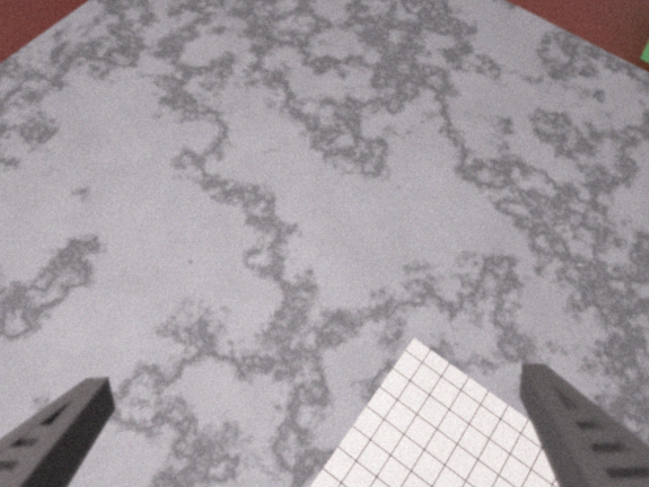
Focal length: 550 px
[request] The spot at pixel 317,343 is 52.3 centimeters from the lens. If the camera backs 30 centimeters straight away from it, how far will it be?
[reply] 82.3 centimeters
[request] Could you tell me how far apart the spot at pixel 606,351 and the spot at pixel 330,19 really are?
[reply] 52 centimeters
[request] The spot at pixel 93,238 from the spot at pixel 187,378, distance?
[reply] 17.3 centimeters
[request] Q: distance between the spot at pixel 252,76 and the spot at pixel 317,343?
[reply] 33.8 centimeters
